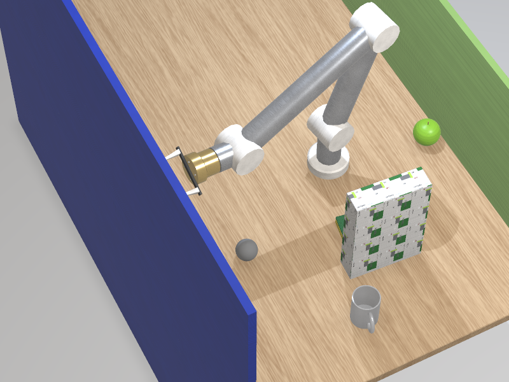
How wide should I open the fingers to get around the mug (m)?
About 0.07 m.
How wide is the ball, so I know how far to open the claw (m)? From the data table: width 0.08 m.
0.08 m.
